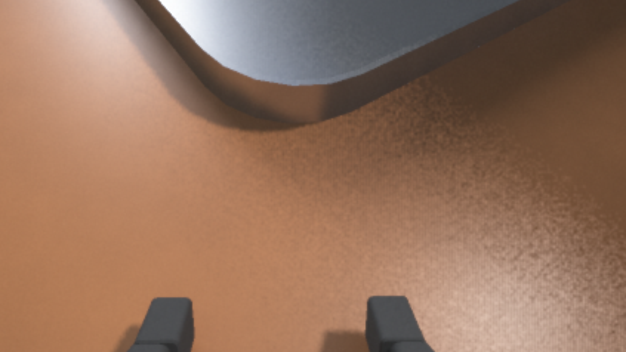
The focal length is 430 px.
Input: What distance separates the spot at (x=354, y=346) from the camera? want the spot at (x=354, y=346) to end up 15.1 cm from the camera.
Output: 12.5 cm.
